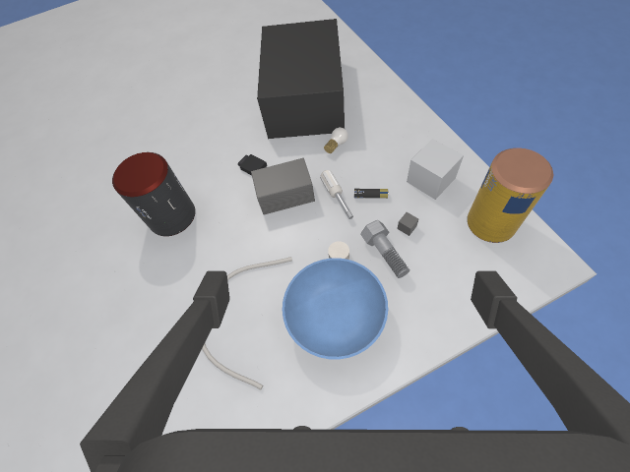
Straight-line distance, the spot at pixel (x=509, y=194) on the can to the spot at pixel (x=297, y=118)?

0.342 m

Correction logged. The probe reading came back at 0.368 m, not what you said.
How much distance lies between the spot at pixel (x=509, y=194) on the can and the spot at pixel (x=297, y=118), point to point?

0.368 m

